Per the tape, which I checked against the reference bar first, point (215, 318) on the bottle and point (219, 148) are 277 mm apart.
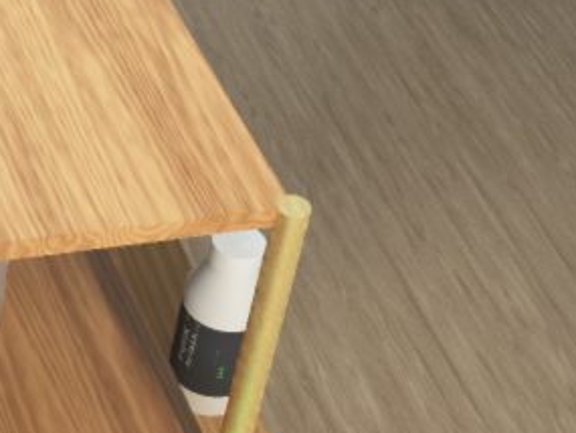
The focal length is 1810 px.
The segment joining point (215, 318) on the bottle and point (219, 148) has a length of 277 mm.
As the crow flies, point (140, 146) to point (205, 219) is 42 mm.
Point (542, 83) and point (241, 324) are 1543 mm apart.
